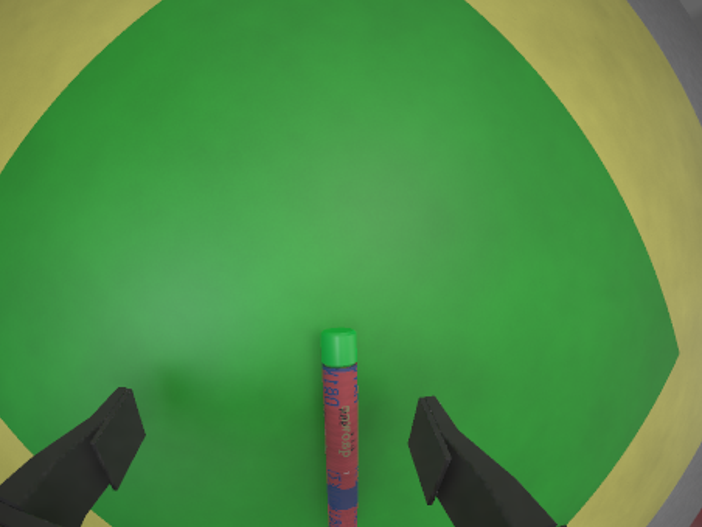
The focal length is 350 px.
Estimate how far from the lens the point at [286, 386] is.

121 millimeters

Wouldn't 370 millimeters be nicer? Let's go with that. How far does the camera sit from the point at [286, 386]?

121 millimeters

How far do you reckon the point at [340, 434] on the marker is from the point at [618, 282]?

173 millimeters

